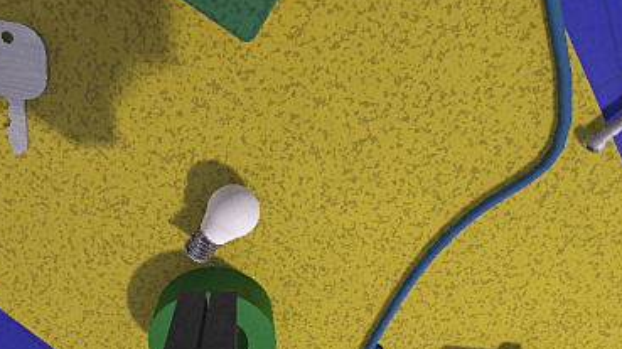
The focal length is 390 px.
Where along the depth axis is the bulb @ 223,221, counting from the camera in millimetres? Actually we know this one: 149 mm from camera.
149

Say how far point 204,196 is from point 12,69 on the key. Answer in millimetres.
88

